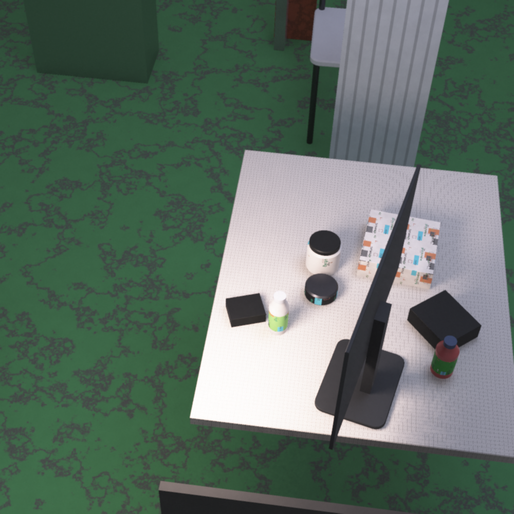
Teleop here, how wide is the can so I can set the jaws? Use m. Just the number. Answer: 0.08
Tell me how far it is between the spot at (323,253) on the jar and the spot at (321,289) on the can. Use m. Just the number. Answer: 0.09
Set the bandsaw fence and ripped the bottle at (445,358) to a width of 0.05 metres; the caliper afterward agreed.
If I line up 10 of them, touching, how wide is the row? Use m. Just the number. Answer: 0.5
